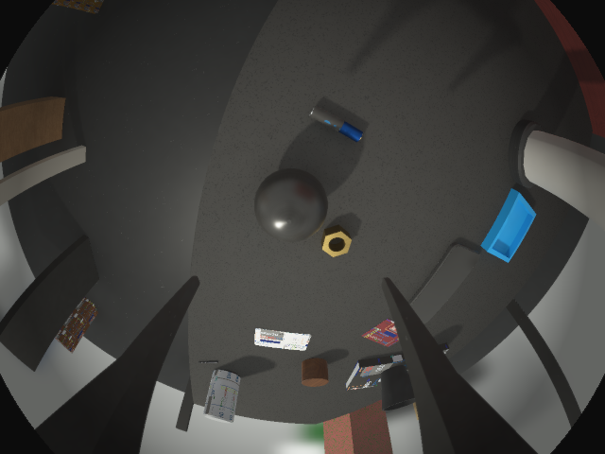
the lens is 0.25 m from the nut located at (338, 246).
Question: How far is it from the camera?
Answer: 0.25 m

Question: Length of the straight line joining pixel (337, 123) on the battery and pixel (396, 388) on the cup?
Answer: ~0.54 m

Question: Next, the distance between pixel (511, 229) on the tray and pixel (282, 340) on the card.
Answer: ~0.487 m

